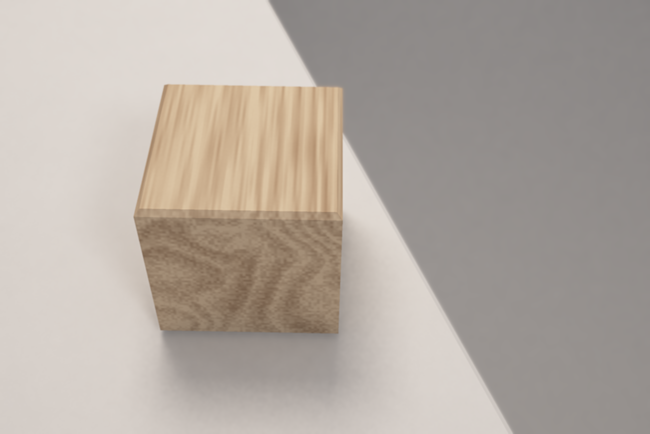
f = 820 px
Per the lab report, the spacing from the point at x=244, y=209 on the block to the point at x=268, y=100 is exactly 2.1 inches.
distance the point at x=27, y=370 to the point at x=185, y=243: 3.2 inches.
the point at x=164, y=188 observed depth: 10.5 inches.
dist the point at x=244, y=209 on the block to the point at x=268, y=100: 2.1 inches.
